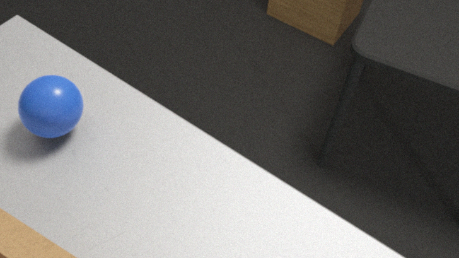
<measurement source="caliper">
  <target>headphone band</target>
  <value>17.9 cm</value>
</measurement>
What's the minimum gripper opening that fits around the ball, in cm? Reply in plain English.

3.9 cm wide.

